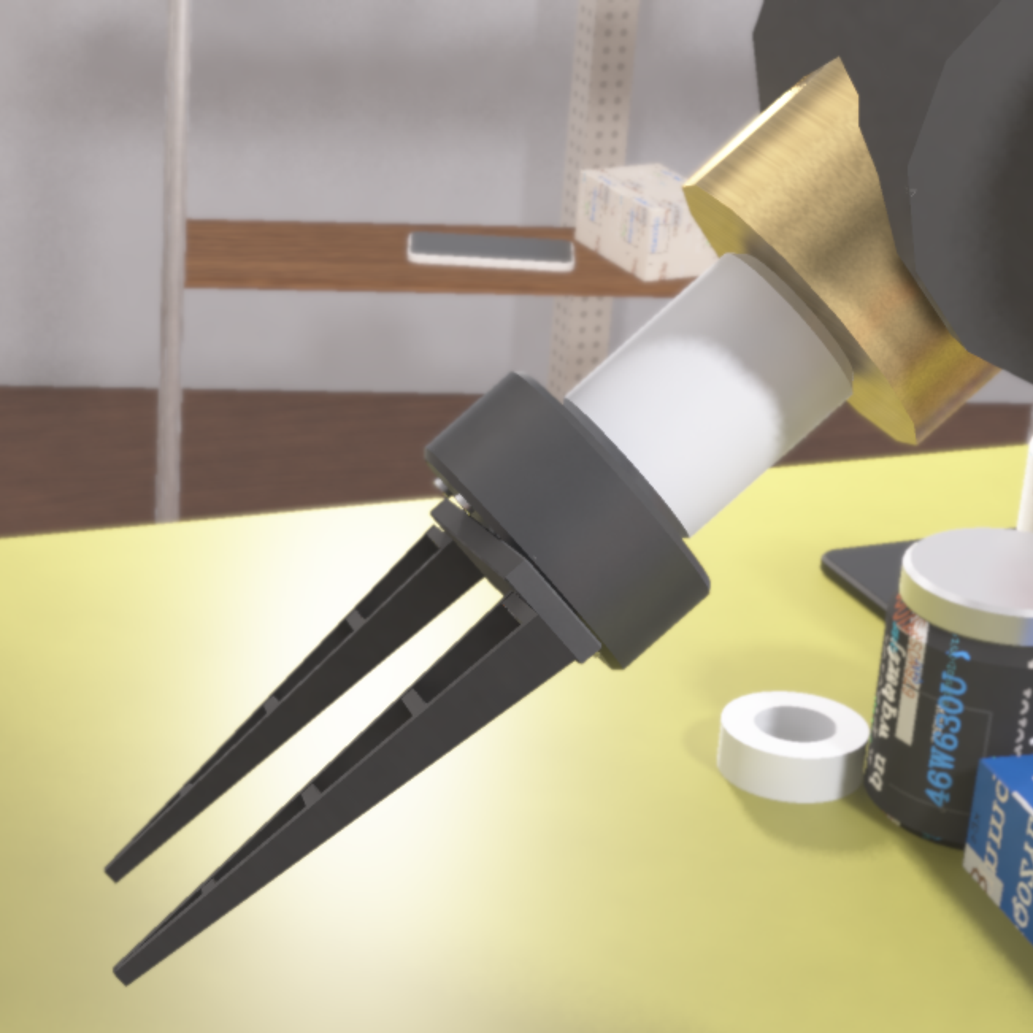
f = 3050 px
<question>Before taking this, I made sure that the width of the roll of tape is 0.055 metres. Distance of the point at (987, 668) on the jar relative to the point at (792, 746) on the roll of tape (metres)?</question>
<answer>0.093 metres</answer>
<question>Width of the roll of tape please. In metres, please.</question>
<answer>It's 0.055 metres, as stated.</answer>
